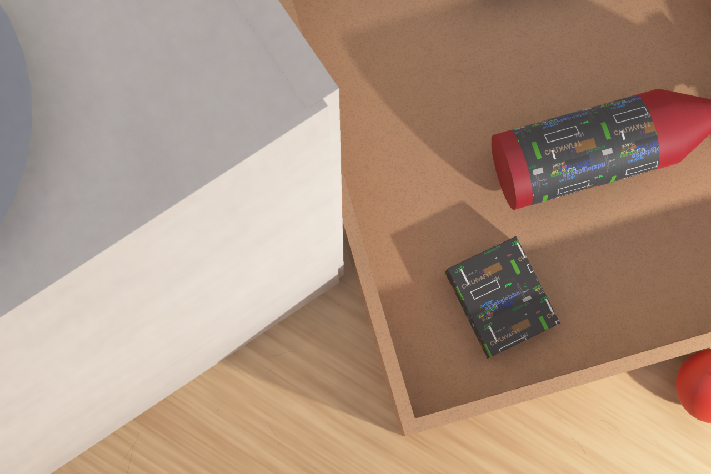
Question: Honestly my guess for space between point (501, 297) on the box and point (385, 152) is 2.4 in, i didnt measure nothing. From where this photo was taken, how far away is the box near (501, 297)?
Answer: 41.4 in

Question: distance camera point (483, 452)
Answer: 41.7 in

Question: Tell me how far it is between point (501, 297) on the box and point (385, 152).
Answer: 6.8 in

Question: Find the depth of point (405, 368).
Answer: 42 in

